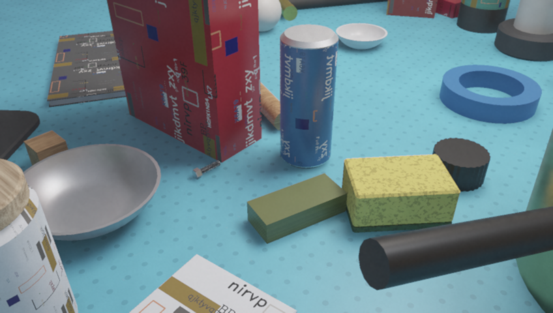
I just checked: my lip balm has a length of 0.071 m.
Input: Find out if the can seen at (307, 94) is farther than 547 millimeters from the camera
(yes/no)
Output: no
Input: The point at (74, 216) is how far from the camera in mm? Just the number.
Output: 429
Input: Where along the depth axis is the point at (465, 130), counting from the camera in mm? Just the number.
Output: 553
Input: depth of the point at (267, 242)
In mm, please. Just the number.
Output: 404
